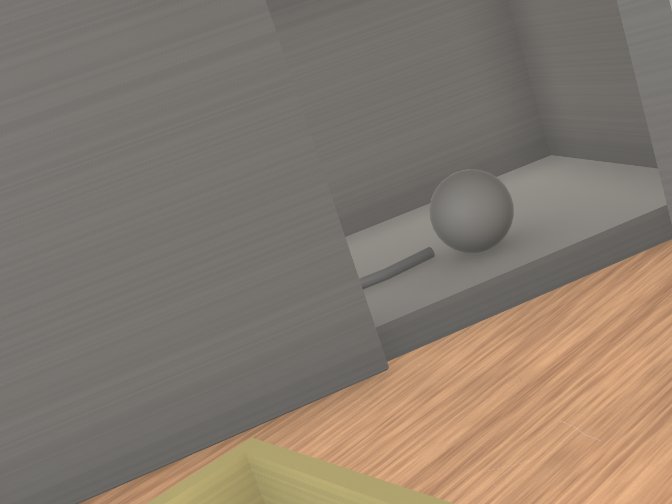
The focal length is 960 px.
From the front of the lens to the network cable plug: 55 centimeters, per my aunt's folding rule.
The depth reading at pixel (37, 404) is 39 centimeters.
